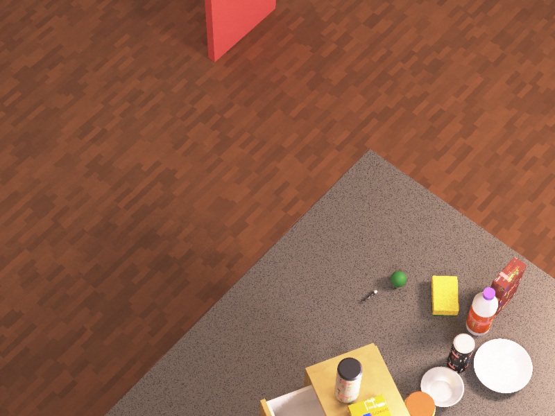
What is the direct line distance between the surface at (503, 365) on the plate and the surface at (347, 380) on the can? 71 centimetres
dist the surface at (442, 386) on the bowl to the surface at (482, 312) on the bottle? 22 centimetres
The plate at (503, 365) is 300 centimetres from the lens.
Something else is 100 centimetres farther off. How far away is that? 400 centimetres
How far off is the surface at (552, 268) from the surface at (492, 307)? 101 centimetres
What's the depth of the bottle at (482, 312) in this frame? 294 centimetres
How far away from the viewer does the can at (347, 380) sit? 245 centimetres
